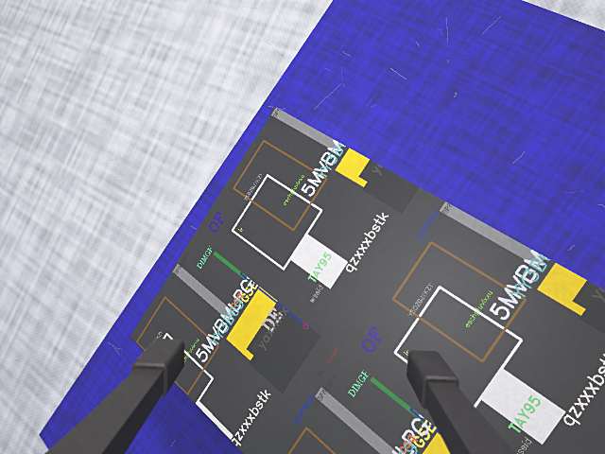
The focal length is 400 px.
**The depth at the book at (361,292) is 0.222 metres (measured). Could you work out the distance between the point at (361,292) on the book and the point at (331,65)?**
~0.173 metres.

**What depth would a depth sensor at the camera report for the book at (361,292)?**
0.222 metres.

